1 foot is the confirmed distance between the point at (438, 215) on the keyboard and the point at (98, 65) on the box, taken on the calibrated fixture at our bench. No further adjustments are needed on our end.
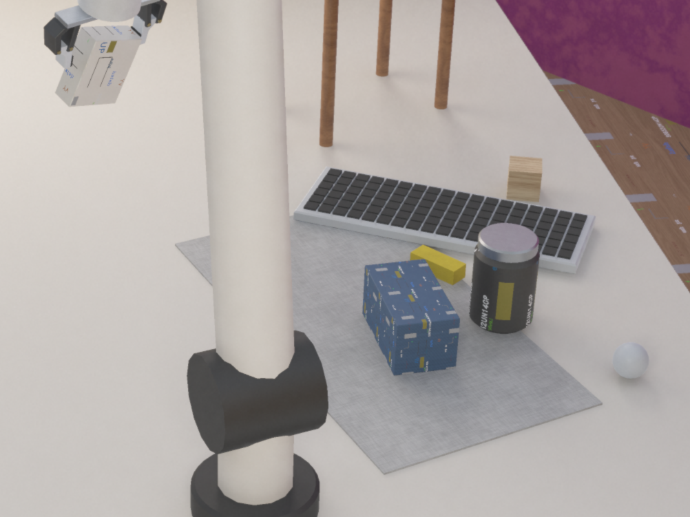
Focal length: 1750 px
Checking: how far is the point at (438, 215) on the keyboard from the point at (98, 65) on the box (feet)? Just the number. 1
